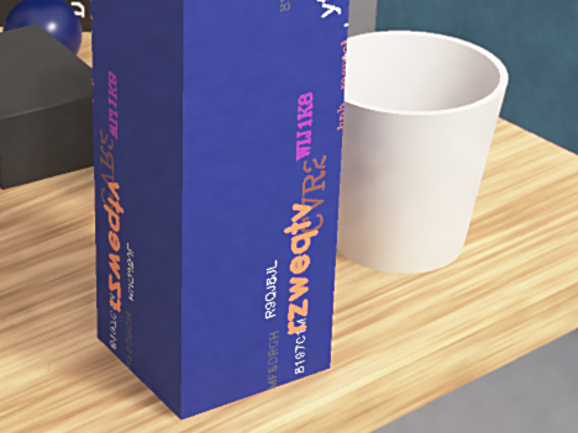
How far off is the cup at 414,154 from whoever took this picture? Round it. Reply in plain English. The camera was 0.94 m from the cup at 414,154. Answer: The camera is separated from the cup at 414,154 by 0.94 m.
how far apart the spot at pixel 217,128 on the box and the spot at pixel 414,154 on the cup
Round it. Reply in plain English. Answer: Measured in 3D, the distance from the spot at pixel 217,128 on the box to the spot at pixel 414,154 on the cup is 0.16 m.
